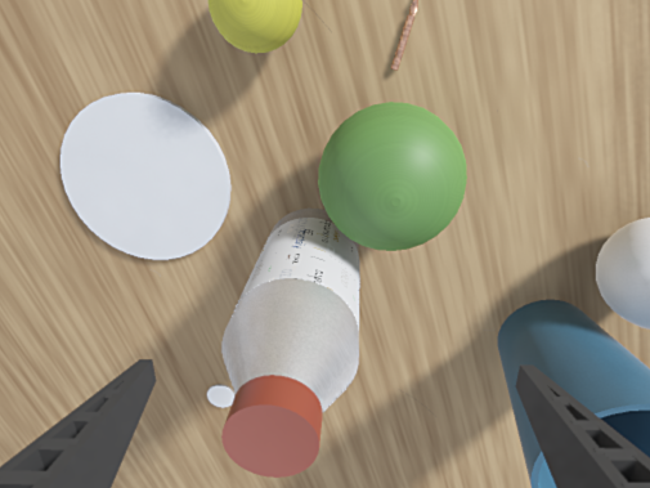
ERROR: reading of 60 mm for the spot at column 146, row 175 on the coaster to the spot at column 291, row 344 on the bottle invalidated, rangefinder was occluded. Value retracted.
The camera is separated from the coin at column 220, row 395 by 310 mm.
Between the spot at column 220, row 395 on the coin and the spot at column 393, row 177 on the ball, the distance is 211 mm.
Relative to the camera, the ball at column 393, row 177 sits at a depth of 175 mm.
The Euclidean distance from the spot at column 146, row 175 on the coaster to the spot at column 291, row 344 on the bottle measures 146 mm.
